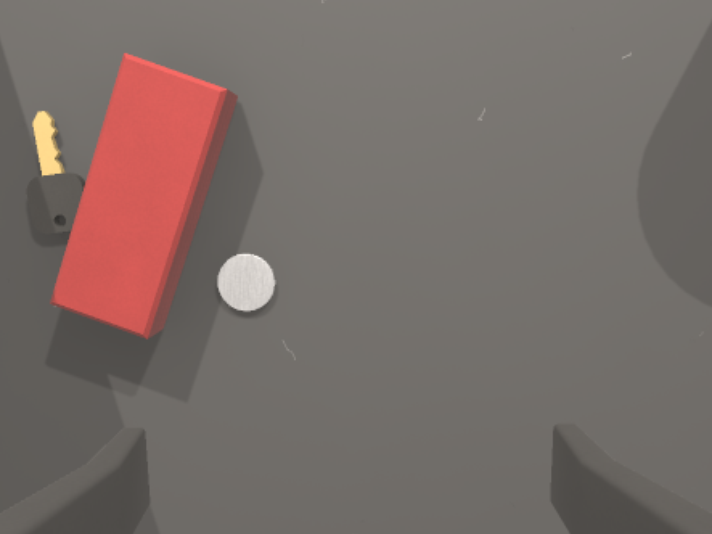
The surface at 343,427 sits 21 cm from the camera.
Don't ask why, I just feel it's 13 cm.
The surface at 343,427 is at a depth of 21 cm.
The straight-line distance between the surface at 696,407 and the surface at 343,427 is 11 cm.
